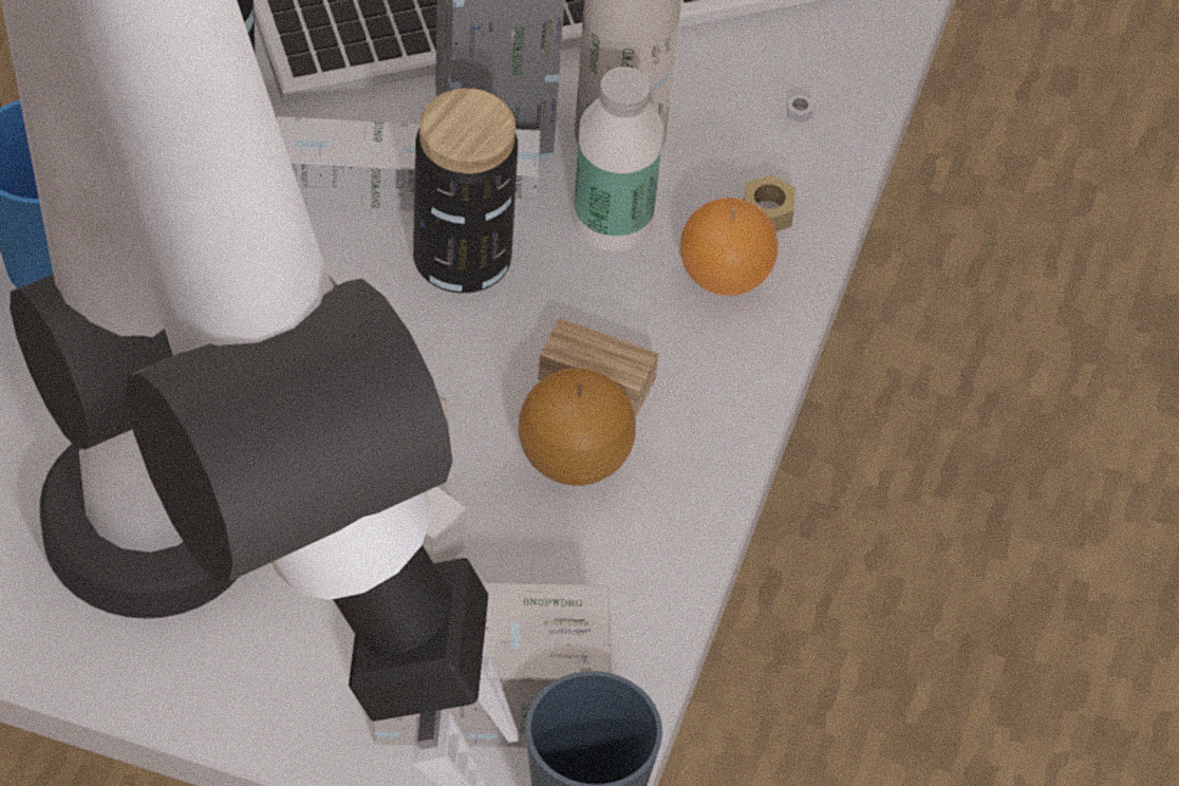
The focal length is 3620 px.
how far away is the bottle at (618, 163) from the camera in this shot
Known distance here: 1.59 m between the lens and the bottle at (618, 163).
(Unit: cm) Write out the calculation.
Distance from the camera ~ 159.0 cm (your figure)
So the depth is 159.0 cm.
